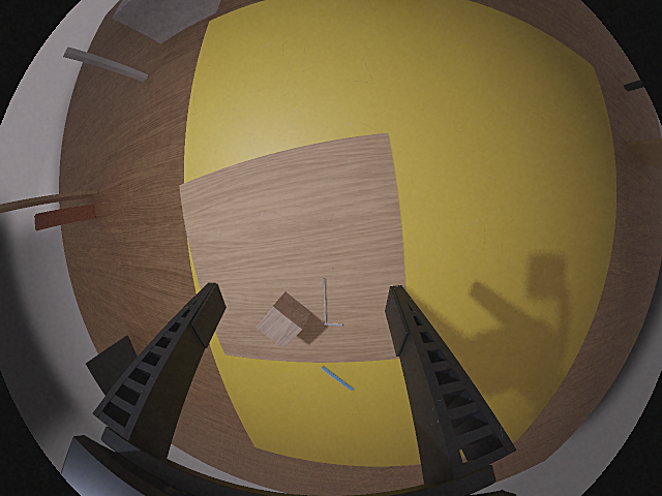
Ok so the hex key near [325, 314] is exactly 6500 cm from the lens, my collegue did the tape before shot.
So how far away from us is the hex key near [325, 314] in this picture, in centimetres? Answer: Roughly 27 cm. The 6500 cm figure must have the wrong number or unit.
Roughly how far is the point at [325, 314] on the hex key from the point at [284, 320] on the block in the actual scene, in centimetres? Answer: 6 cm
